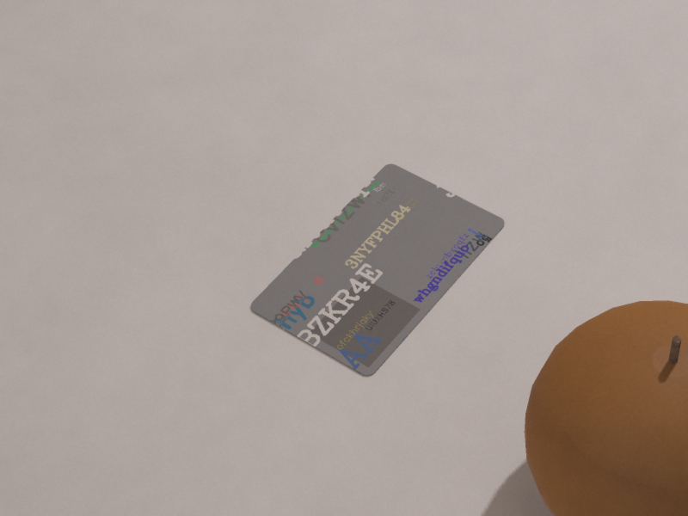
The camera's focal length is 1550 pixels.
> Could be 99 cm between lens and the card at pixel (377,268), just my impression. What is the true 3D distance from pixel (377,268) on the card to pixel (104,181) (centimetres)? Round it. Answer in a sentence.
They're about 12 cm apart.
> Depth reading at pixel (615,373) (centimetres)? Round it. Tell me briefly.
44 cm from the camera.
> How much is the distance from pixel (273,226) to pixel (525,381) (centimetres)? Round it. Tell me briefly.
Roughly 11 cm.
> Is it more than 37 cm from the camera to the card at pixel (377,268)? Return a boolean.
true
